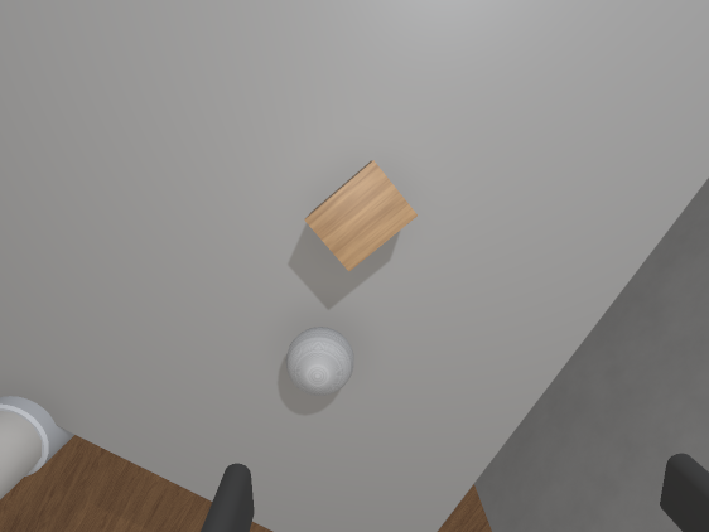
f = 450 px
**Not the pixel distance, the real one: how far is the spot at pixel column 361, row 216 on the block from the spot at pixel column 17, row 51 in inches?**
Close to 13.7 inches.

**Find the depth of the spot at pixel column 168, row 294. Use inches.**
I'd estimate 18.2 inches.

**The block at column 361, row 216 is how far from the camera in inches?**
The camera is 14.9 inches from the block at column 361, row 216.

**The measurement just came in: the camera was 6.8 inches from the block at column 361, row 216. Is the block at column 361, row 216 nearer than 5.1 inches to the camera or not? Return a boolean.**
False

